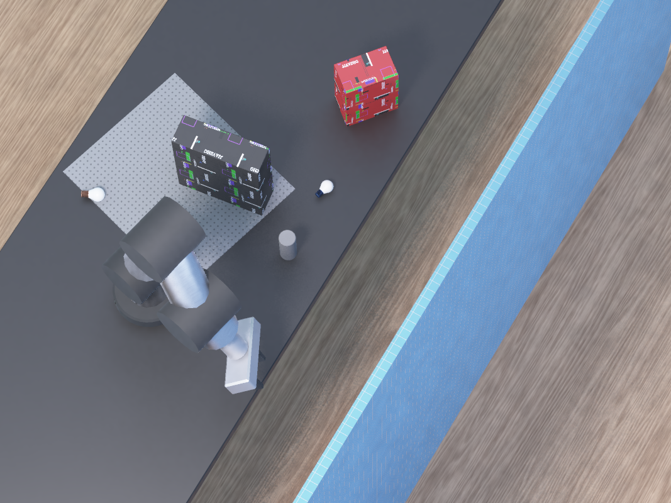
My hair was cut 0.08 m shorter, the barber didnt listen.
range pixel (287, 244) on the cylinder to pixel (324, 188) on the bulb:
0.16 m
